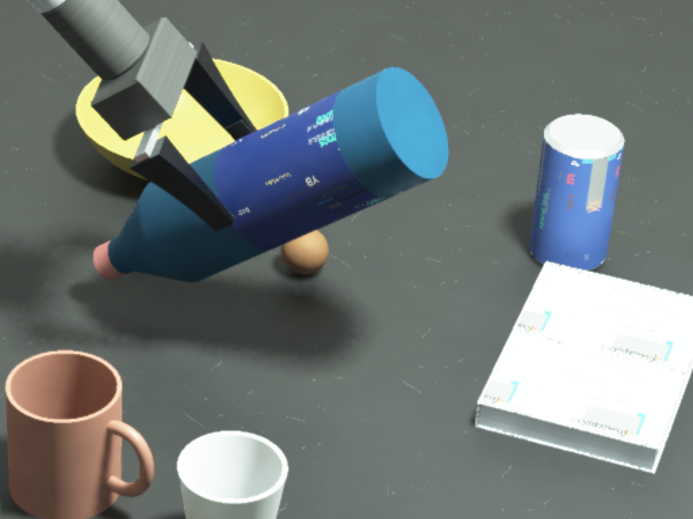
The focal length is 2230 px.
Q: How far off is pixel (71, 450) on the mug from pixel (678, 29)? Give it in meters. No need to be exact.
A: 0.9 m
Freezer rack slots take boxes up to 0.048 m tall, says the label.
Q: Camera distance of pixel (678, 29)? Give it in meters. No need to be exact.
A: 2.3 m
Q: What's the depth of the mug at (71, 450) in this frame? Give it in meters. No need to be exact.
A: 1.6 m
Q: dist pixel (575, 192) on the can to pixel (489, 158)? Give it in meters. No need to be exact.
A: 0.2 m
